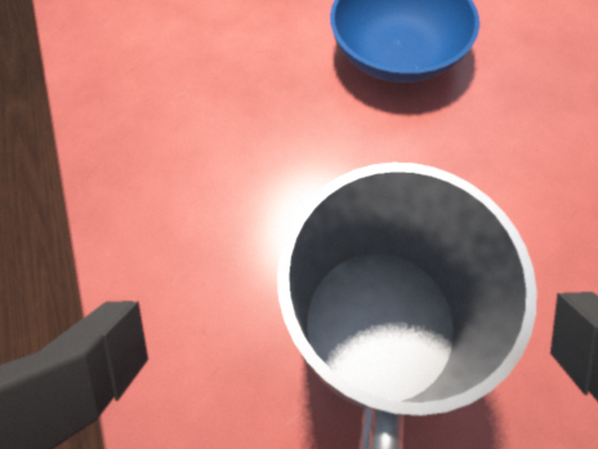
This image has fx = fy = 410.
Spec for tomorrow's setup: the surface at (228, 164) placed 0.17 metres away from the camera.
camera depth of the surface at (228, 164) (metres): 0.255
